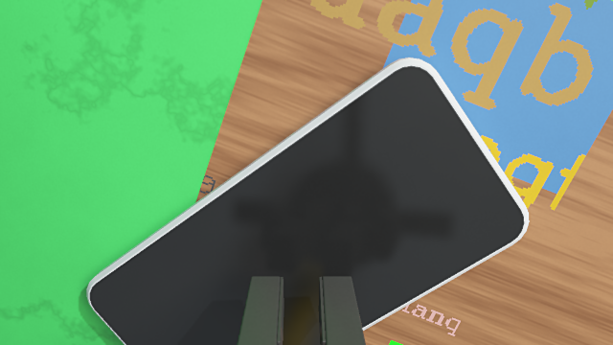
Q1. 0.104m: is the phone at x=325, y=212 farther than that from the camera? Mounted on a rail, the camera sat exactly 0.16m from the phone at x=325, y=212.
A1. yes

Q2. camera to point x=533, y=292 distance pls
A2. 0.17m

